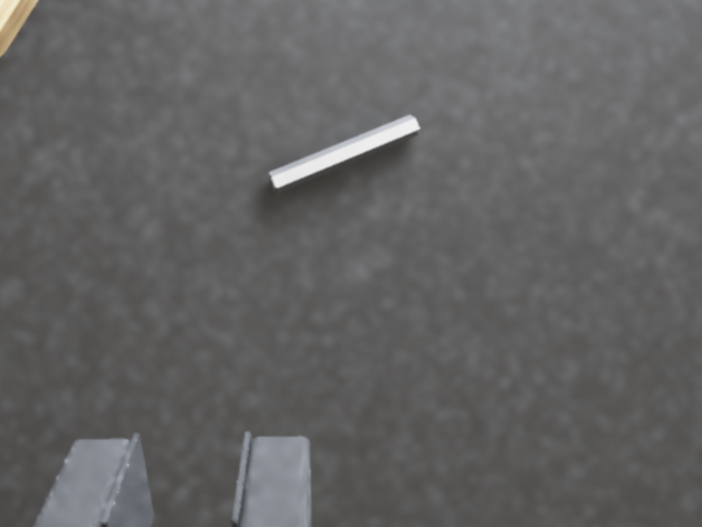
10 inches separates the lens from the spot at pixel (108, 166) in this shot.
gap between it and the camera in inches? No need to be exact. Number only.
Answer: 10
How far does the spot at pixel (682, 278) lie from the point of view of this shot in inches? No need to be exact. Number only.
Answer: 13
